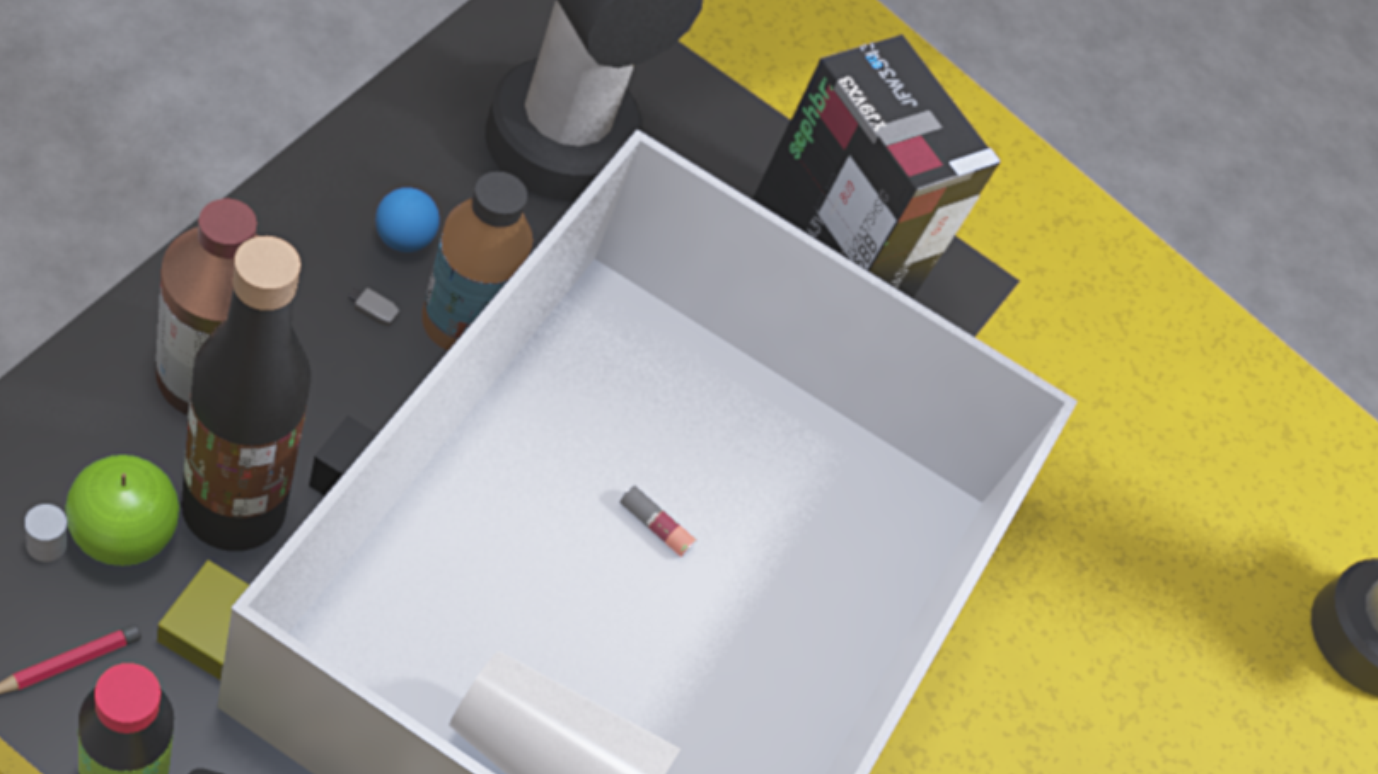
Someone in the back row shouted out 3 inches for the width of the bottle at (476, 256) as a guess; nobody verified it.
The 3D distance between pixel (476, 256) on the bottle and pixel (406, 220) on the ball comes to 4 inches.
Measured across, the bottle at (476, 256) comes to 2 inches.
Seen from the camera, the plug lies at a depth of 45 inches.
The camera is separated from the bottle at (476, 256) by 42 inches.
